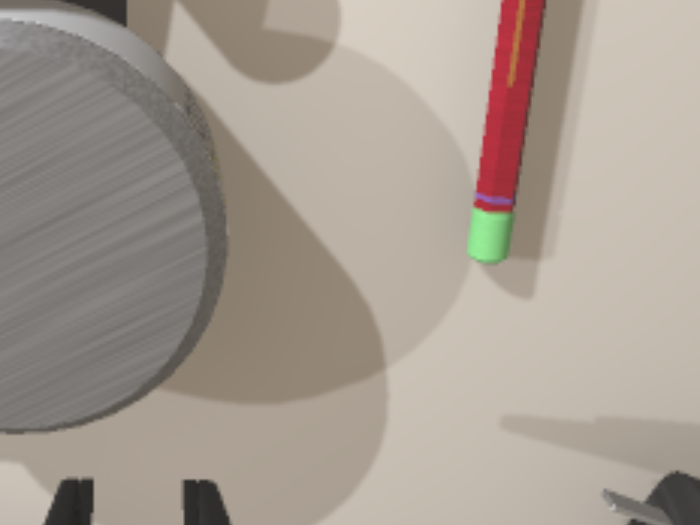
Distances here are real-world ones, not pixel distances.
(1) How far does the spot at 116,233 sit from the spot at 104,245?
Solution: 0.3 centimetres
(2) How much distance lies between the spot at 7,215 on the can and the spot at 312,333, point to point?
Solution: 8.4 centimetres
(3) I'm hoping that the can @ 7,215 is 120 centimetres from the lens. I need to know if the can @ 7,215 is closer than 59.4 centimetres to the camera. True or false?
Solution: true
